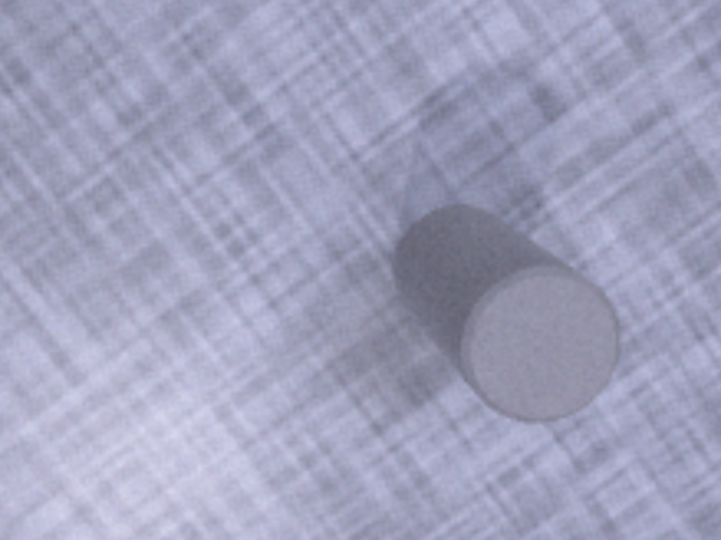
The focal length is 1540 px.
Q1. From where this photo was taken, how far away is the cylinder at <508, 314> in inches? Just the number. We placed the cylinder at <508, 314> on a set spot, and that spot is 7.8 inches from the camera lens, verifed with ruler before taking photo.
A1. 7.8

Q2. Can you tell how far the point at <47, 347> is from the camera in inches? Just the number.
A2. 9.5

